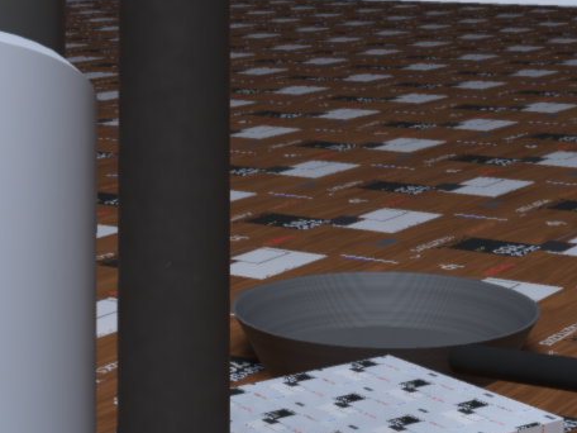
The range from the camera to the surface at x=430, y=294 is 53.6 in.
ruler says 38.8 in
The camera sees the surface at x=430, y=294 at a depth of 38.8 in.
